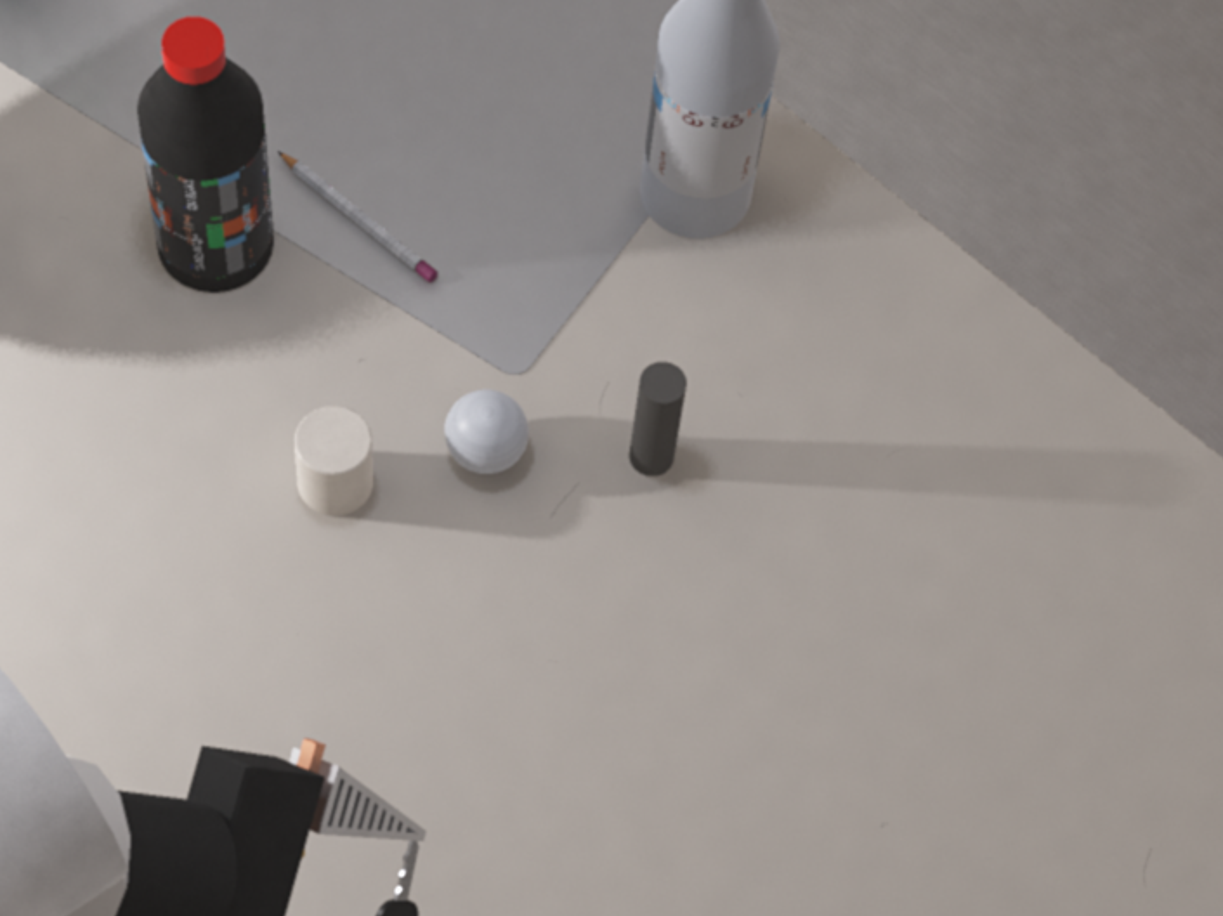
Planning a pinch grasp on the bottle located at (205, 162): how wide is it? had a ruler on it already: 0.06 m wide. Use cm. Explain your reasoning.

Physical size ≈ 6.0 cm (from the question)
So the width is 6.0 cm.
